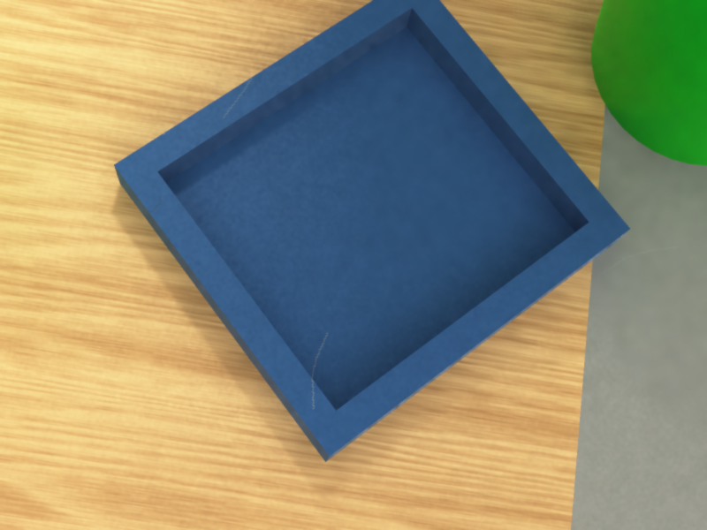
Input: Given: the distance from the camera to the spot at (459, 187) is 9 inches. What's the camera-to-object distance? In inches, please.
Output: 9 inches
